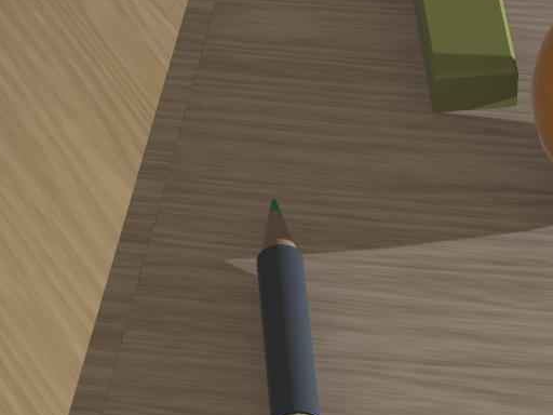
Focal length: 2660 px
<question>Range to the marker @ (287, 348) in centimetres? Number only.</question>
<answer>78</answer>
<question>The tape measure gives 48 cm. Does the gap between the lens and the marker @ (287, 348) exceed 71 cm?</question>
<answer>No.</answer>
